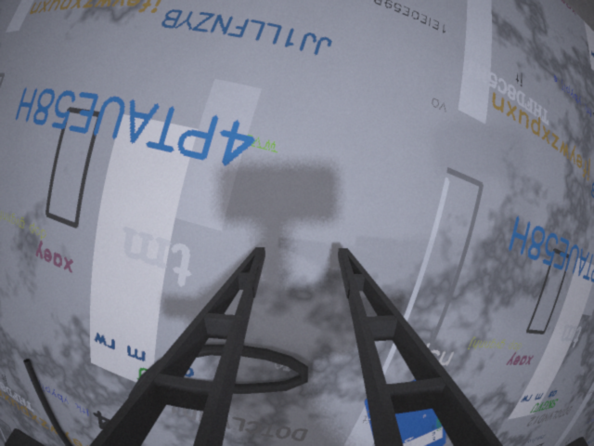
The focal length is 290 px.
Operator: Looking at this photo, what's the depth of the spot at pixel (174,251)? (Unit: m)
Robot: About 0.132 meters.
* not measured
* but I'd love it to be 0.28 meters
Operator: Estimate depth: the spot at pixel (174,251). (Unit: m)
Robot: About 0.132 meters.
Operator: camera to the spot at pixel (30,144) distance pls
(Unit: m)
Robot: About 0.119 meters.
